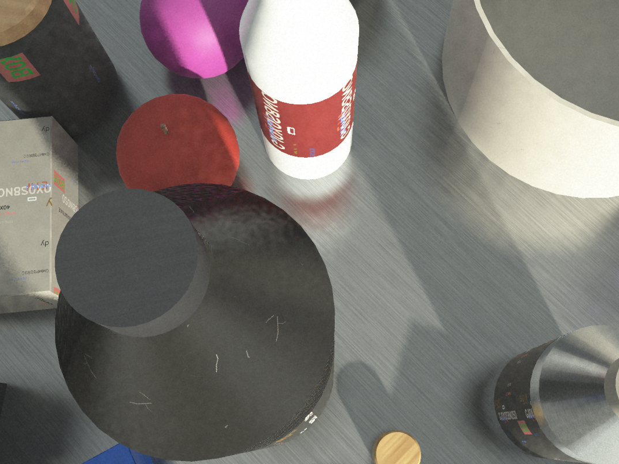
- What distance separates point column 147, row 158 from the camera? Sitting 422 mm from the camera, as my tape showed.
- 422 mm.
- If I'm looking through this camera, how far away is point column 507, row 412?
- Approximately 398 mm.
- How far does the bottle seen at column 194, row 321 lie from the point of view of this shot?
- Approximately 169 mm.
